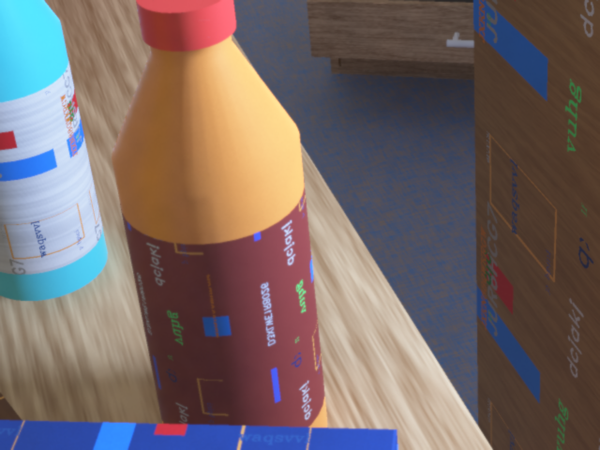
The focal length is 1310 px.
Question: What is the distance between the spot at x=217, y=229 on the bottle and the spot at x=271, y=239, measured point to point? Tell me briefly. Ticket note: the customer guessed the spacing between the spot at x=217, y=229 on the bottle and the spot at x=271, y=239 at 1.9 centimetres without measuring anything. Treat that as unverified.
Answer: ~2 centimetres

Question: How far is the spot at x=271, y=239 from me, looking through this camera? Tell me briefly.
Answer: Maybe 43.1 centimetres.

